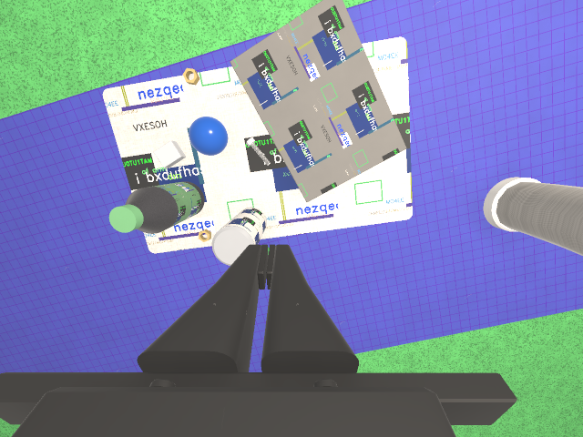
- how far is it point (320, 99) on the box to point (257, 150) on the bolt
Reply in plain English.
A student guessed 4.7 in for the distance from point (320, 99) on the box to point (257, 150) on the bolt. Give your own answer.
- The segment joining point (320, 99) on the box and point (257, 150) on the bolt has a length of 4.9 in.
